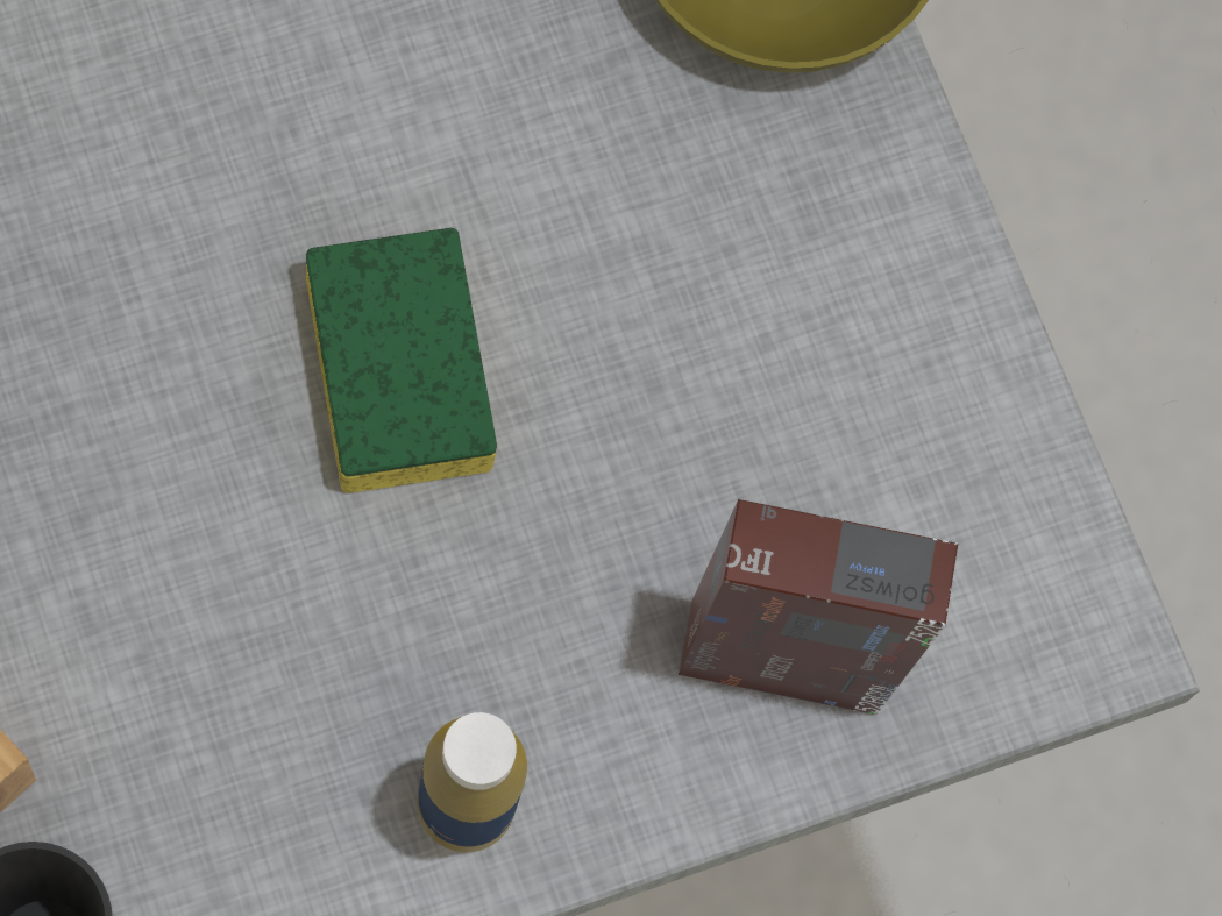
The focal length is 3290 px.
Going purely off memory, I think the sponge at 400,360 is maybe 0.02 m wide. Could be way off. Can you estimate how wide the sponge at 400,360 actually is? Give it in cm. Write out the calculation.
Distance ≈ 149.6 cm
Endpoints: (321, 373), (478, 346)
Apparent size = √((478 - 321)² + (373 - 346)²) = 159 px
Actual size = distance × apparent size / focal length = 149.6 × 159 / 3290 = 7.2 cm
